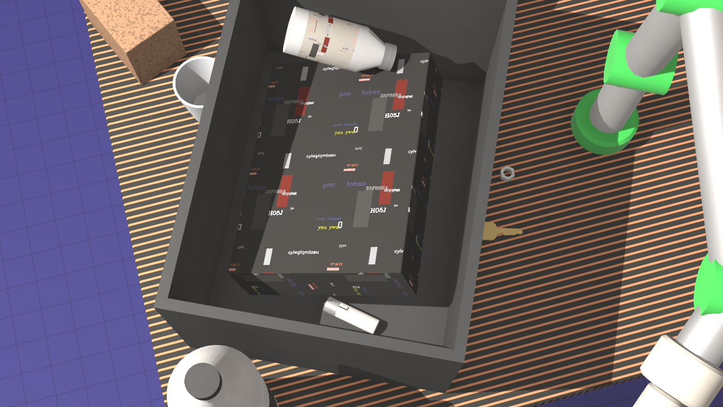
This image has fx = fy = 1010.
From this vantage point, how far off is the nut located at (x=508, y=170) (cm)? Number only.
123.9
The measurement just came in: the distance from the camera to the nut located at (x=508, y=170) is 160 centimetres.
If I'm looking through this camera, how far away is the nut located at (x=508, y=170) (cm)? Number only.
160
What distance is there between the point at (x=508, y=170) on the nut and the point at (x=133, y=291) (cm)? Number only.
137.4
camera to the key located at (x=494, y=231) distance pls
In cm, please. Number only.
157
